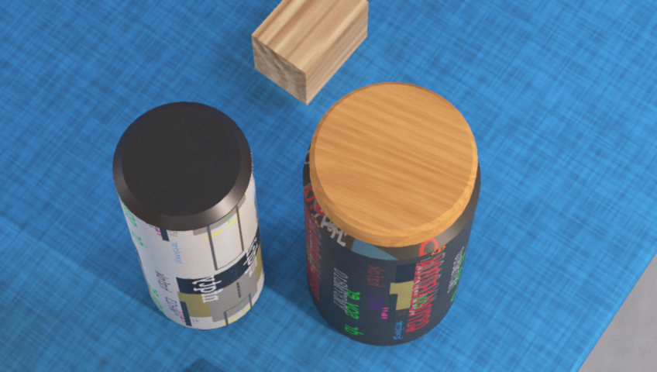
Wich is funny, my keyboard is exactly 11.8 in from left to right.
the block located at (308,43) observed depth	29.1 in
